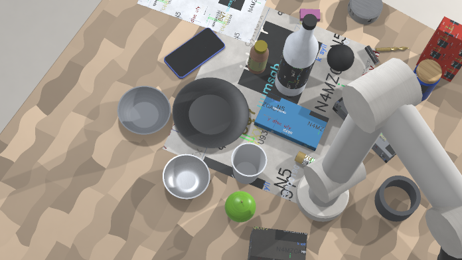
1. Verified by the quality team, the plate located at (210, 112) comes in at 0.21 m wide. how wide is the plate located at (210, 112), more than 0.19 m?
yes
